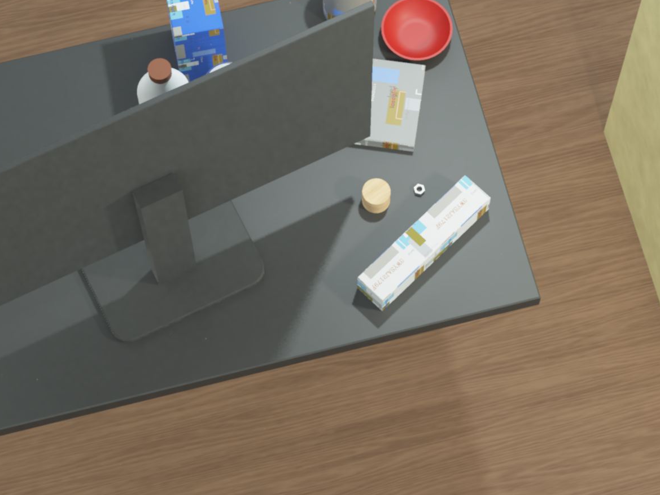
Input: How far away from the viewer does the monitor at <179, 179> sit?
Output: 2.57 m
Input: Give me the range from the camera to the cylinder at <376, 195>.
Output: 2.8 m
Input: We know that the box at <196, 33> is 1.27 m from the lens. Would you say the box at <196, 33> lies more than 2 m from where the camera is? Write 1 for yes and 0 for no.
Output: 0
